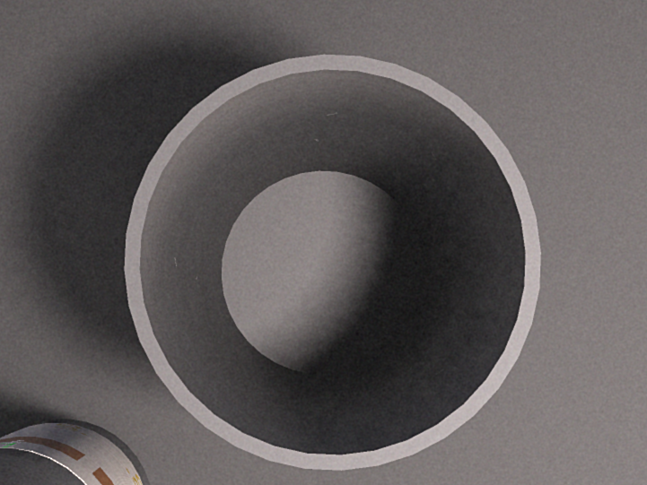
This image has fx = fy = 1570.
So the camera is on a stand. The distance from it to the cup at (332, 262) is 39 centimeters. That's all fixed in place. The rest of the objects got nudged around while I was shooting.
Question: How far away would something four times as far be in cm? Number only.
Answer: 156

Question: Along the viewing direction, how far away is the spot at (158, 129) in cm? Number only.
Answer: 39.5

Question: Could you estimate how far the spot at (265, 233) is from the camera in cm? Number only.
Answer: 39

